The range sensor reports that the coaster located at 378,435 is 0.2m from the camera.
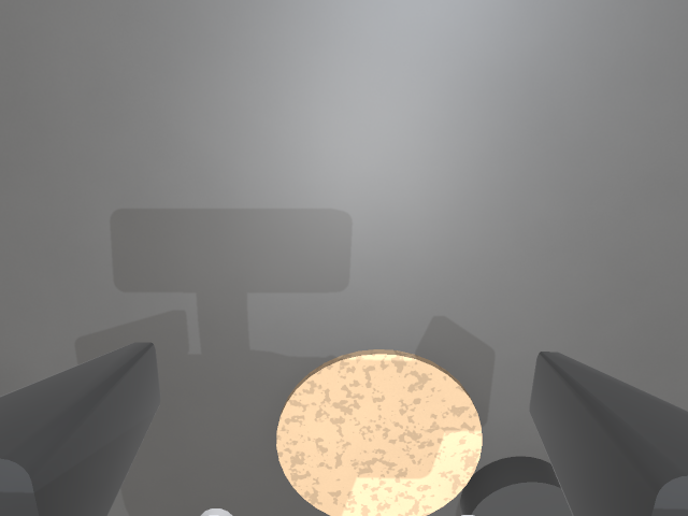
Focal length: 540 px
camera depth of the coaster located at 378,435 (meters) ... 0.2
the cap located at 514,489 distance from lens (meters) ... 0.194
